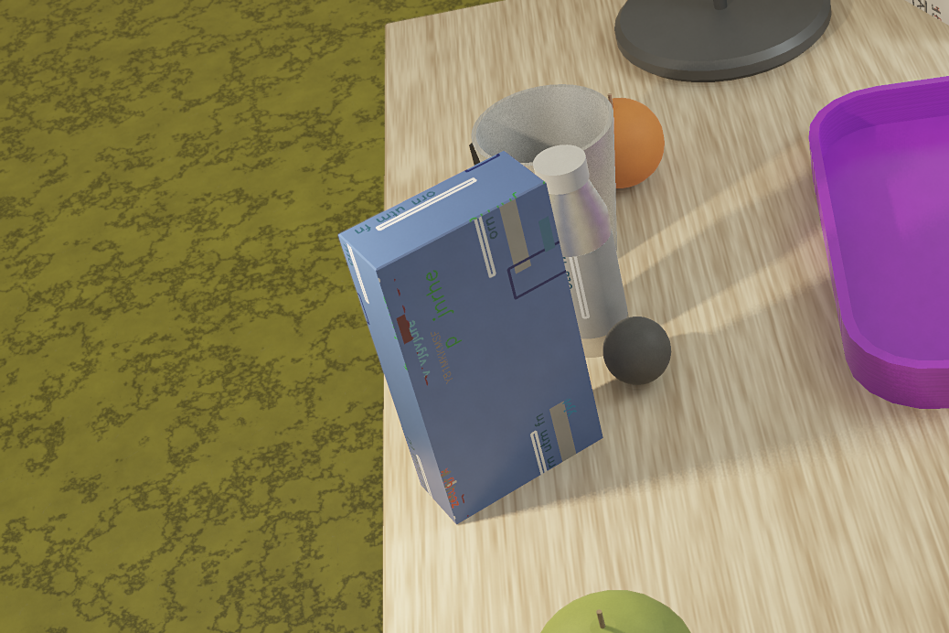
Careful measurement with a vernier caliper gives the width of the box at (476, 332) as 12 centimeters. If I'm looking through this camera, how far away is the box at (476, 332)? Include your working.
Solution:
Physical span = 12.0 cm (your figure)
Endpoints: (383, 369), (573, 306)
Apparent span = √((573 - 383)² + (369 - 306)²) = 200 px
Focal length ≈ 1620 px
Depth = focal length · physical span / apparent span = 1620 · 12.0 / 200 = 97.2 cm
